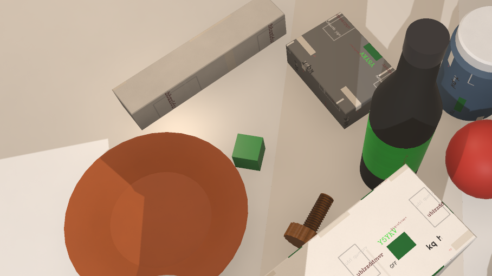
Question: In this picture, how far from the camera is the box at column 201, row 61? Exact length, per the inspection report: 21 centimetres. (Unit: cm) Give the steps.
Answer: True size ≈ 21.0 cm (from the question)
Opposite edges: (126, 110), (279, 8)
Apparent size = √((279 - 126)² + (110 - 8)²) = 184 px
Focal length ≈ 530 px
Depth = focal length × true size / apparent size = 530 × 21.0 / 184 = 60.5 cm
